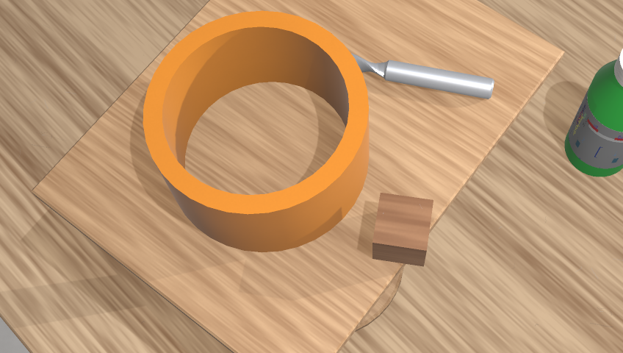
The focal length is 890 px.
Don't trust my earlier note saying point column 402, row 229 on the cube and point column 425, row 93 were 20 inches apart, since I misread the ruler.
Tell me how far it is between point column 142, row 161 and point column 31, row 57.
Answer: Approximately 12.8 inches.
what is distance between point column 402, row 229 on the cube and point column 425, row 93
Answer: Estimated: 3.1 inches.
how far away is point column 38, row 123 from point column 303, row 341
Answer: Around 14.7 inches, point to point.
